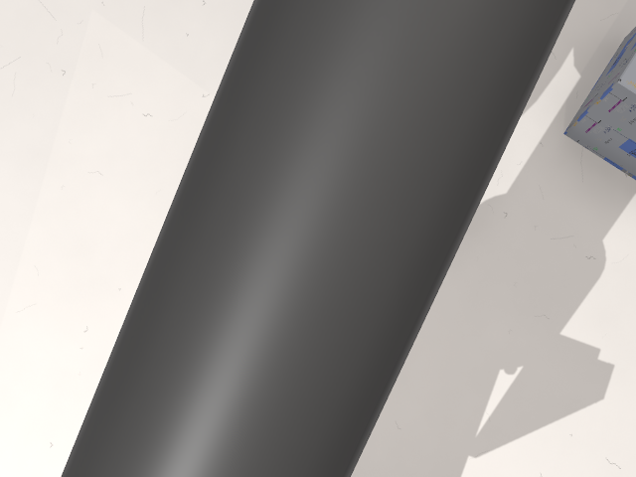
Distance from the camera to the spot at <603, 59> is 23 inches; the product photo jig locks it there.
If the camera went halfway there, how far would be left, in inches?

That comes to 11.5 inches.

